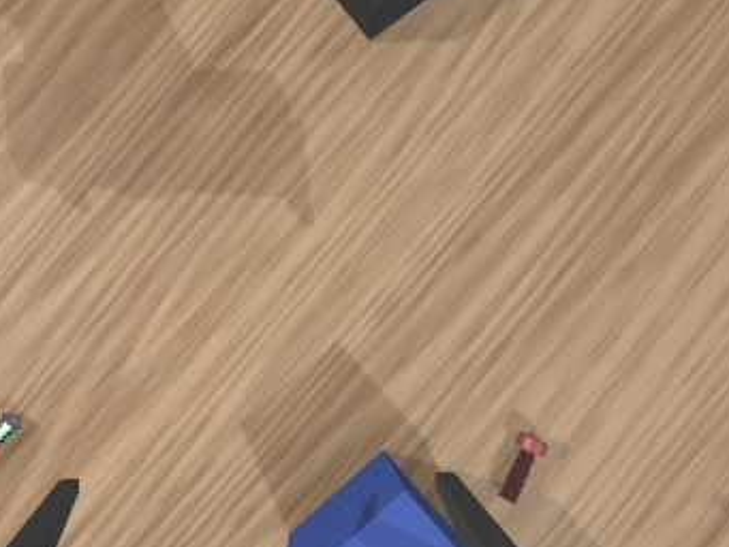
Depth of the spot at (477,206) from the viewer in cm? 26.4 cm
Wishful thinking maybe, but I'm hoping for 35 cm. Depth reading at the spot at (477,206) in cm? 26.4 cm
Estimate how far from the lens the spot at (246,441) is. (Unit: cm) 24.3 cm
